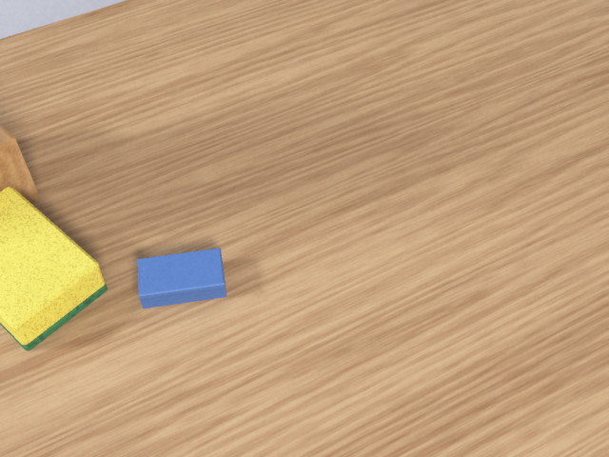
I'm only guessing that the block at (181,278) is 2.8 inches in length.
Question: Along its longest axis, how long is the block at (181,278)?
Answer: 2 inches

